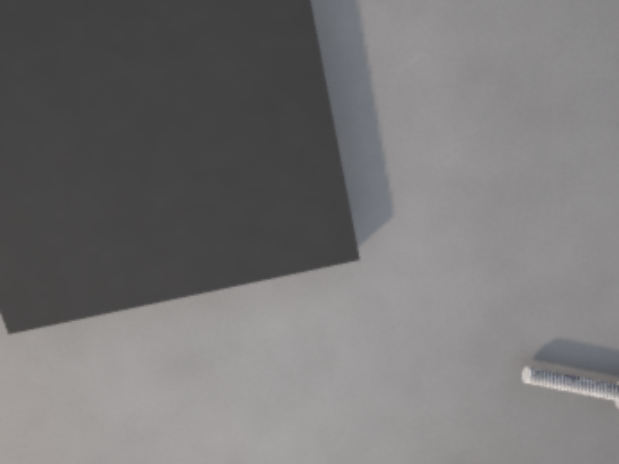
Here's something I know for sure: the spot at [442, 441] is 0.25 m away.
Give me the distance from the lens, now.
0.25 m.
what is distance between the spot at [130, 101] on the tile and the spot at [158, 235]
0.04 m.
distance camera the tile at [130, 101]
0.2 m.
